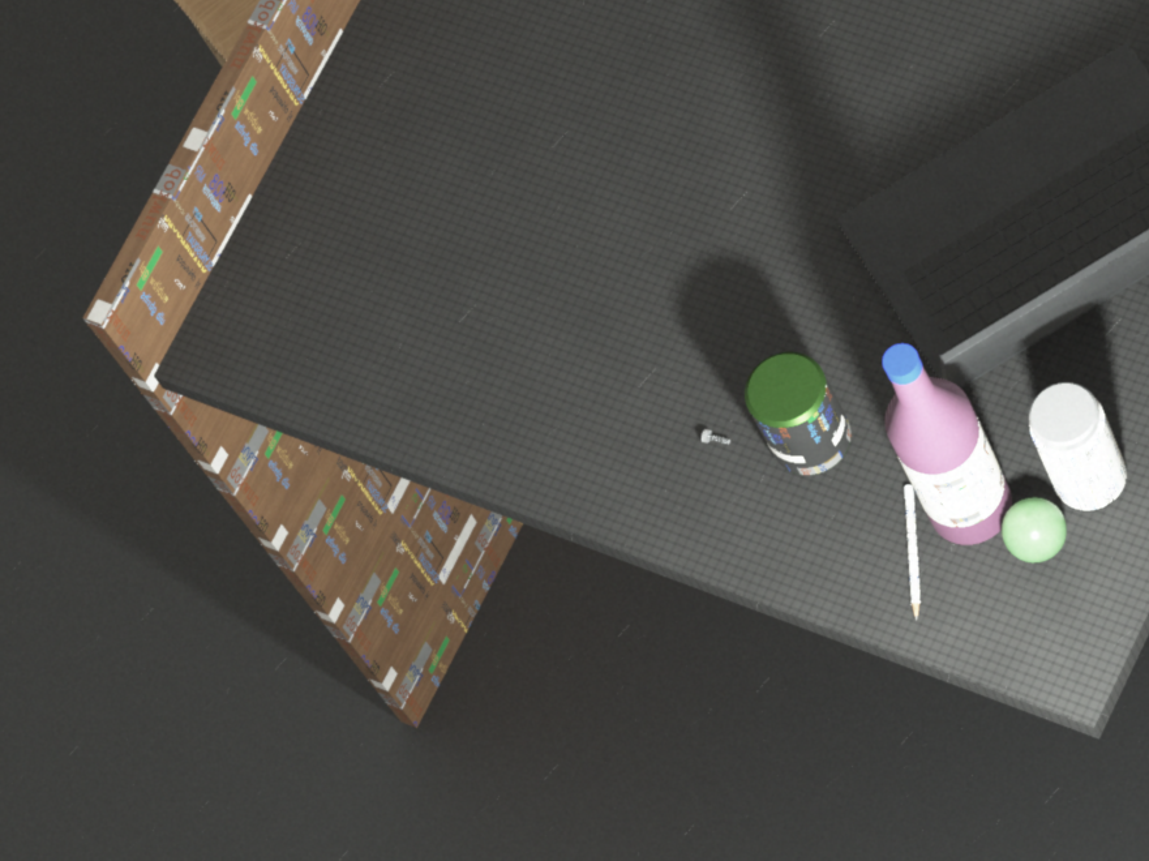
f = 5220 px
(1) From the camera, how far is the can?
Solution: Around 4.59 metres.
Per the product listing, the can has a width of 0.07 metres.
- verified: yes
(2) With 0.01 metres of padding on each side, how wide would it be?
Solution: It works out to 0.09 metres.
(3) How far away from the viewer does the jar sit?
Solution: The depth is 4.42 metres.
